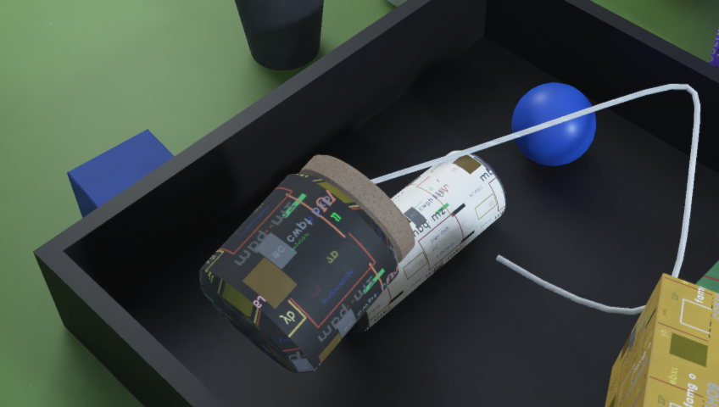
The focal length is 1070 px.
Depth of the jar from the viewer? 0.539 metres.
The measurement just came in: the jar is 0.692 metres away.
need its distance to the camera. 0.692 metres.
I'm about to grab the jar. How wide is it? 0.14 metres.
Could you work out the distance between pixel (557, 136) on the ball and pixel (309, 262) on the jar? 0.305 metres.
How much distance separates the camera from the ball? 0.902 metres.
